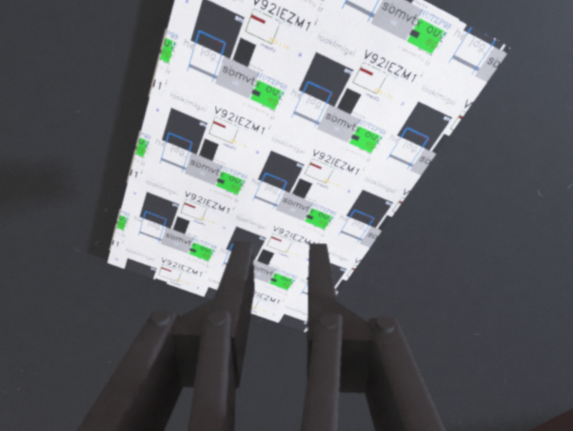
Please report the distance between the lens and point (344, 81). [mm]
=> 198 millimeters.
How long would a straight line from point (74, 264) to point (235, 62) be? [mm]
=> 185 millimeters.
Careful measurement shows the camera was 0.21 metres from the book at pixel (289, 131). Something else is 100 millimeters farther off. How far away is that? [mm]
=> 310 millimeters.
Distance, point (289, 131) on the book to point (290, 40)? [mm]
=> 42 millimeters.
